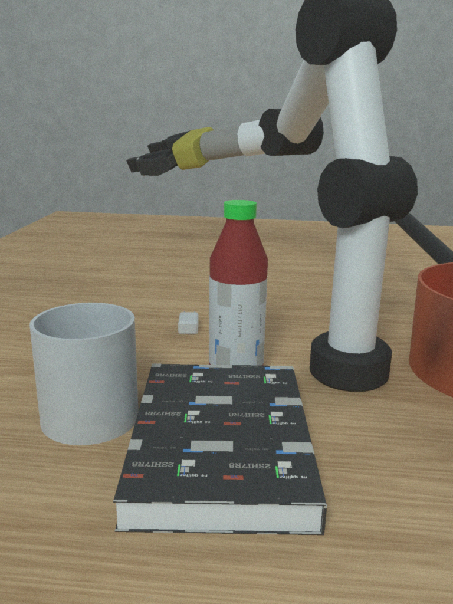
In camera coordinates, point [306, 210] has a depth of 3787 mm.
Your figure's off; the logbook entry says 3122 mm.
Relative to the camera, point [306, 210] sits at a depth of 3122 mm.
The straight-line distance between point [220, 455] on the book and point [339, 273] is 178 mm.
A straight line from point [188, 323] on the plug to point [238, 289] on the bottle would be 131 mm long.
